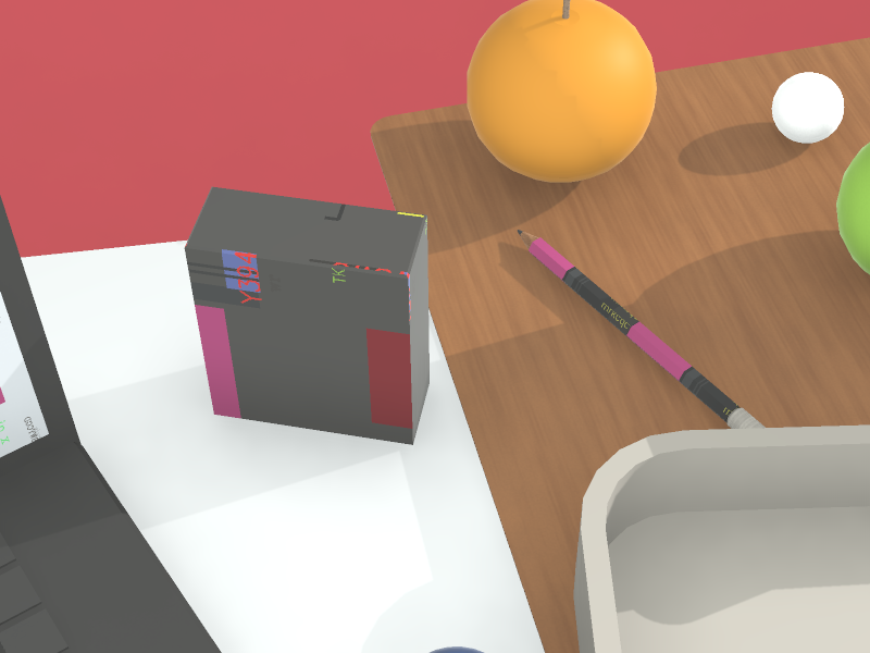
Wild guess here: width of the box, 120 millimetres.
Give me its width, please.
Approximately 77 millimetres.
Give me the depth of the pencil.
The depth is 543 millimetres.
